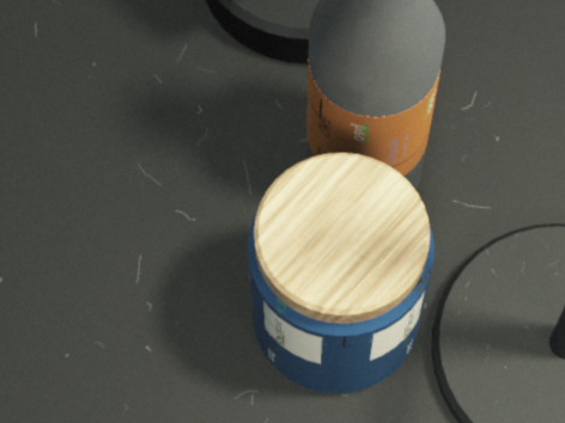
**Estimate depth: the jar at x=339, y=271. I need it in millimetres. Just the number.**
667

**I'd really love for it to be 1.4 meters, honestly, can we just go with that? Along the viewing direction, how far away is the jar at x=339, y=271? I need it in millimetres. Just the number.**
667

